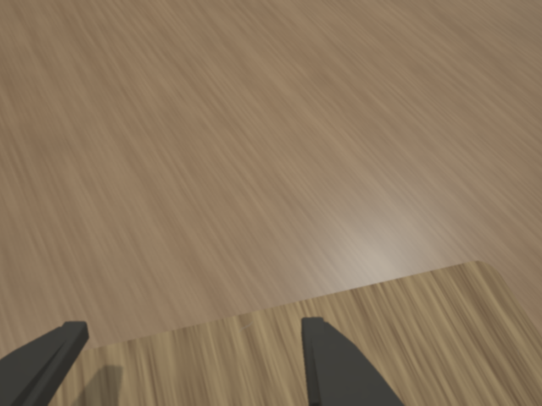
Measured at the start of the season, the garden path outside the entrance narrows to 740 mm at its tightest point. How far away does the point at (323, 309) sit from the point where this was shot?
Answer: Roughly 202 mm
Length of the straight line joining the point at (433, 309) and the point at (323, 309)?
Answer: Roughly 55 mm
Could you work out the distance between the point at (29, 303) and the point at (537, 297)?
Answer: Roughly 236 mm
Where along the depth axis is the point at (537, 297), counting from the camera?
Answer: Roughly 229 mm
